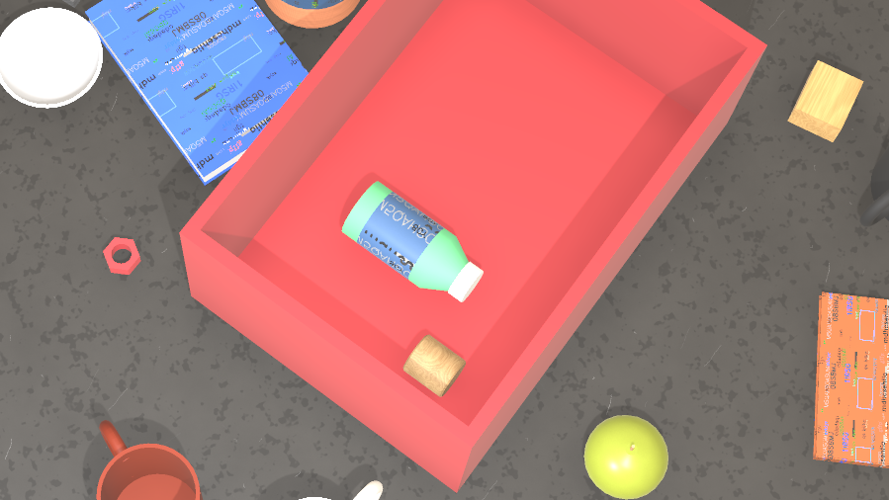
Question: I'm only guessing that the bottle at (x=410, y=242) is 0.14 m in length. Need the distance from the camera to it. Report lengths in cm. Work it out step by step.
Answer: True span ~ 11.3 cm
Edge pixels: (356, 203), (474, 288)
Span in pixels = sqrt((474 - 356)**2 + (288 - 203)**2) = 145 px
Focal length ~ 2190 px
Depth = focal length * true span / span in pixels = 2190 * 11.3 / 145 = 170.7 cm
